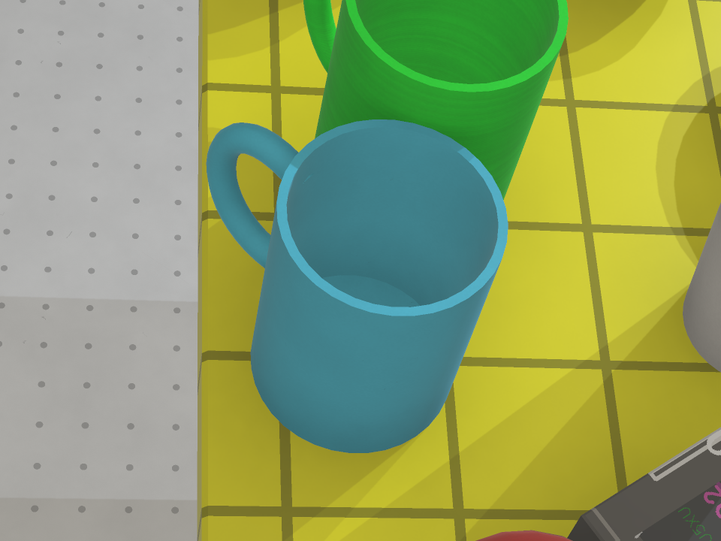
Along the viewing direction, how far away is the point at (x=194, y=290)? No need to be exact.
About 58 inches
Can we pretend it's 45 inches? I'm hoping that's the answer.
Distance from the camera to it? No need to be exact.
About 58 inches
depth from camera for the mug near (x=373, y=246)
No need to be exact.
About 23 inches
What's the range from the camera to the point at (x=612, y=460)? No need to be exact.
About 23 inches
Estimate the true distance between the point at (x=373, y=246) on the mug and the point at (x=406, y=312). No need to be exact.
About 4 inches
